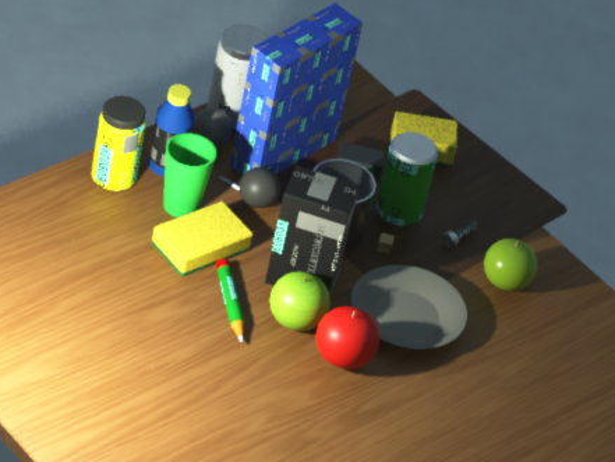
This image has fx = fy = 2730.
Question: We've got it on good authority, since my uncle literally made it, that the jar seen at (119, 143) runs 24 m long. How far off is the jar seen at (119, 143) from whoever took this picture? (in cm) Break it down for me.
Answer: 24 m can't be right, so I'll go by the picture.
True span ≈ 13.3 cm
Edge pixels: (111, 189), (126, 97)
Span in pixels = √((126 - 111)² + (189 - 97)²) = 93 px
Depth = focal length × true span / span in pixels = 2730 × 13.3 / 93 = 390.4 cm
